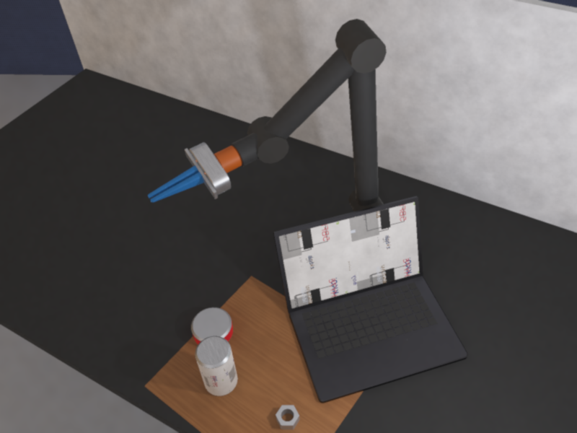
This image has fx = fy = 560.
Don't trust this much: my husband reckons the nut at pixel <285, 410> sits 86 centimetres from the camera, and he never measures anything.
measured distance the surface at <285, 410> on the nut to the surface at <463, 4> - 86.6 centimetres
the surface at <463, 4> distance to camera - 110.4 centimetres
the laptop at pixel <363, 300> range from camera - 120.9 centimetres
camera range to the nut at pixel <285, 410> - 104.9 centimetres
